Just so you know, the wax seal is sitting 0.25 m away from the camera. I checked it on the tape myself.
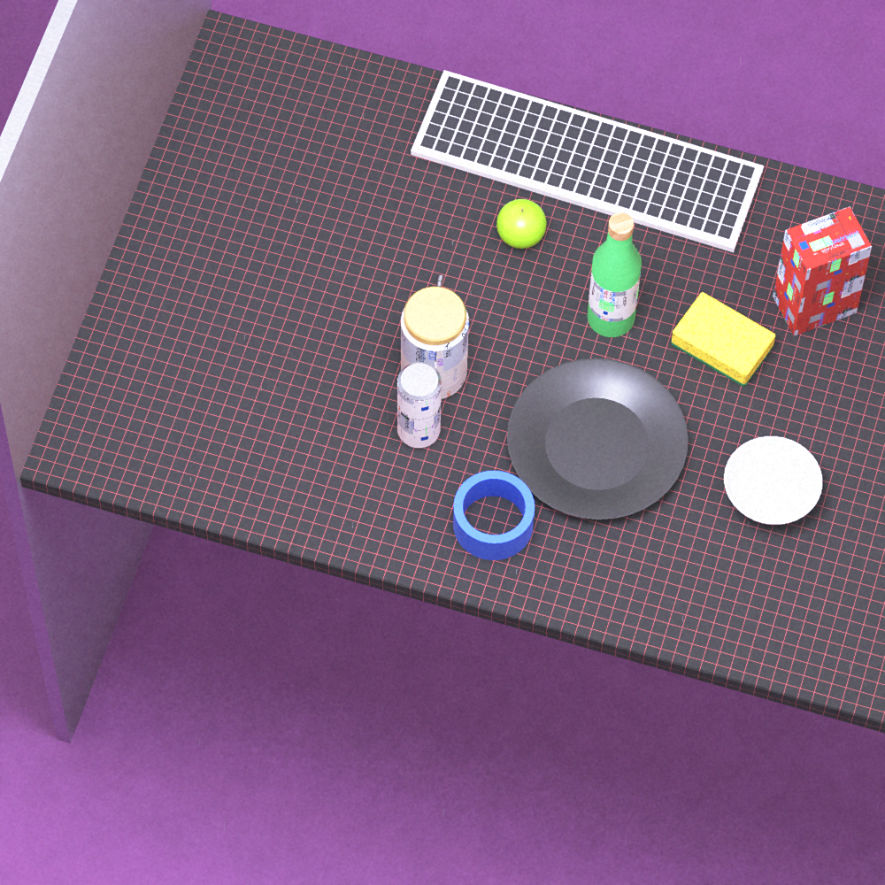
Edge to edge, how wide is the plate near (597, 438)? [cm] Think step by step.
Depth ~ 450.0 cm
Opposite edges: (507, 438), (688, 438)
Span in pixels = 688 - 507 = 181 px
Focal length ~ 3660 px
Real span = depth * span in pixels / focal length = 450.0 * 181 / 3660 = 22.3 cm
